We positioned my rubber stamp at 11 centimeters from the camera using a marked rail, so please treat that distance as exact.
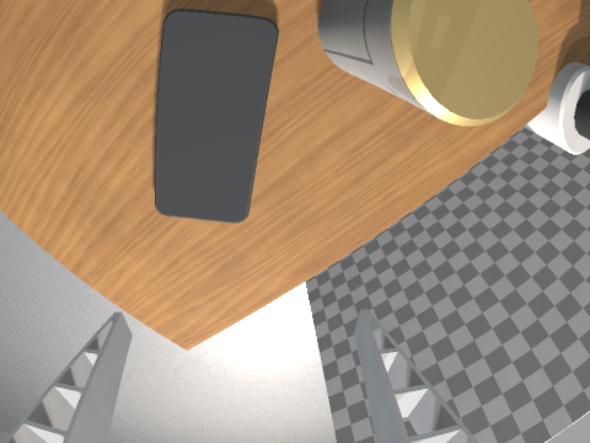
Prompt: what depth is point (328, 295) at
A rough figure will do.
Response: 76 centimeters.

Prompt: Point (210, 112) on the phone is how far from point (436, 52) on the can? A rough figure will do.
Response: 15 centimeters.

